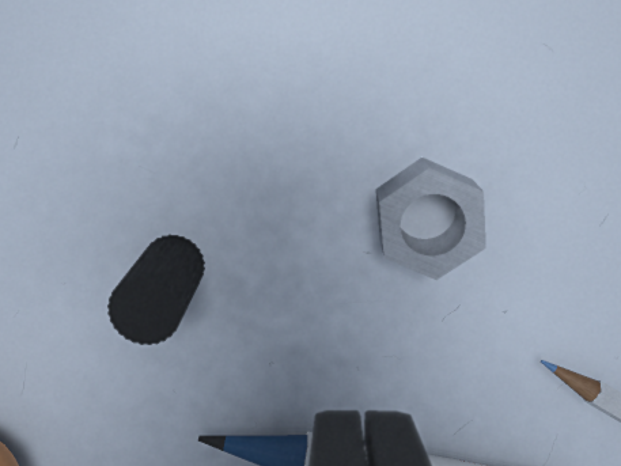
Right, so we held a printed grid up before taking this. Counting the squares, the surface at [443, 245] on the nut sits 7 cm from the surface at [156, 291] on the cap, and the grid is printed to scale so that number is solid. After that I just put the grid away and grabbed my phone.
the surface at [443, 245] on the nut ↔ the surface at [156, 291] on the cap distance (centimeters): 7
